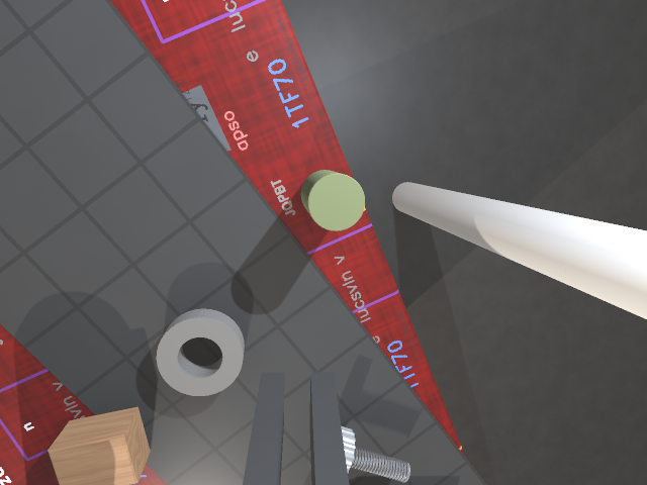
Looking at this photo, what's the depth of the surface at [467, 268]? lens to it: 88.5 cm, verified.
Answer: You said it's 88.5 cm.
